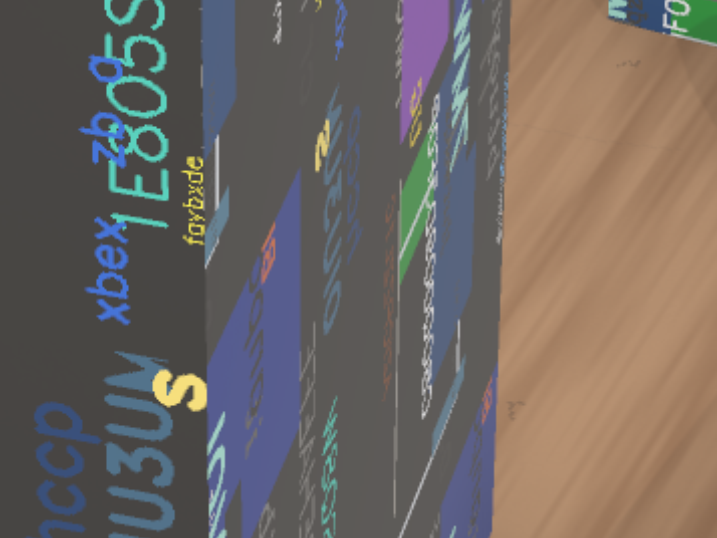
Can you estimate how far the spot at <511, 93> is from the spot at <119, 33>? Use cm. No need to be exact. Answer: 34
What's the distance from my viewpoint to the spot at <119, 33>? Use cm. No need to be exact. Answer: 52
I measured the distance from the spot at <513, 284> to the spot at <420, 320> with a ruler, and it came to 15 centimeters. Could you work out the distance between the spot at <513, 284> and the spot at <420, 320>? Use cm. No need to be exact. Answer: 15
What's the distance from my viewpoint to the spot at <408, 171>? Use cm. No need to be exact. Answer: 67
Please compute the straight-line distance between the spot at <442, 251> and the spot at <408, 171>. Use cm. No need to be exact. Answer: 4
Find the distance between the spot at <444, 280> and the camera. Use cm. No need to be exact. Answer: 71
